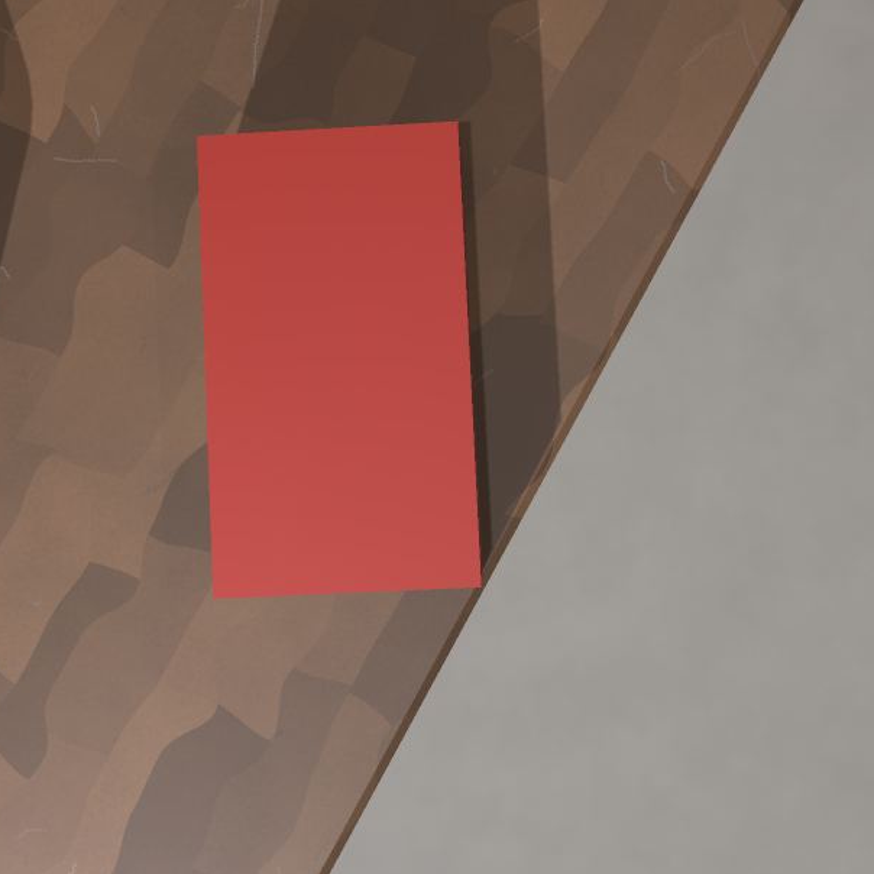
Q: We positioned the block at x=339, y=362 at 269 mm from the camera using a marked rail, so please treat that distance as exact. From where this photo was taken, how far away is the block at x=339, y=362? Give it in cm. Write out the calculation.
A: Depth ≈ 26.9 cm (as stated)
No estimate is needed, so the answer is 26.9 cm.
